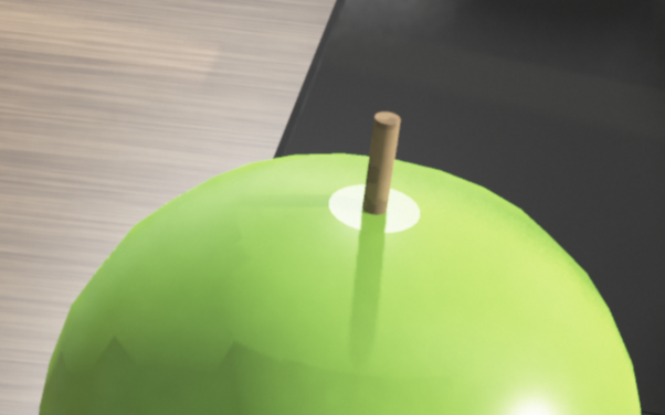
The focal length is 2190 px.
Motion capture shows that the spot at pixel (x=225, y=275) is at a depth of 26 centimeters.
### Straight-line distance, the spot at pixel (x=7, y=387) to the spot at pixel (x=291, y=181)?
about 9.4 centimeters

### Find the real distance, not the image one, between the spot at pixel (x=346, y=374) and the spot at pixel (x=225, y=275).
about 2.1 centimeters

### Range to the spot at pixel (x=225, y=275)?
26 centimeters

